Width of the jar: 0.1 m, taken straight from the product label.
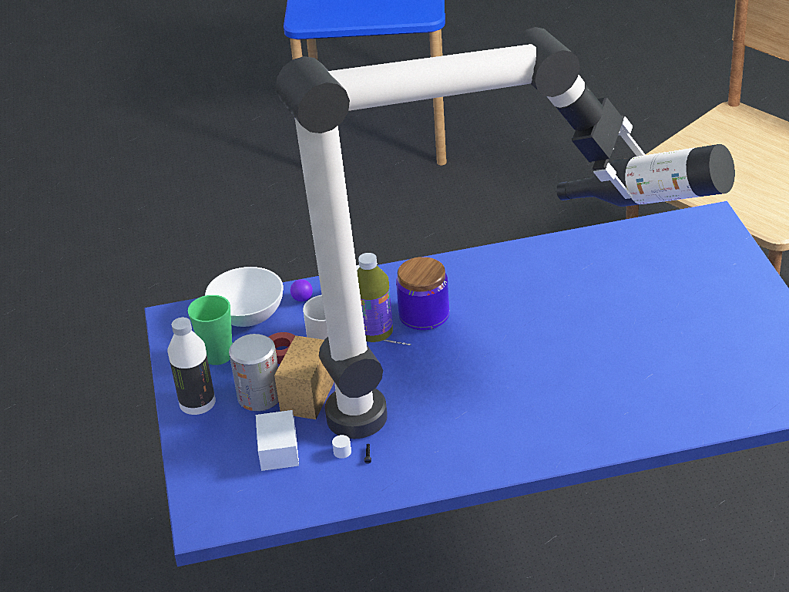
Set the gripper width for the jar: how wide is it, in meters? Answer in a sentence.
That's given as 0.1 m.
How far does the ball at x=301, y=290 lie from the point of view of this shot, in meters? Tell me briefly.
2.89 m.
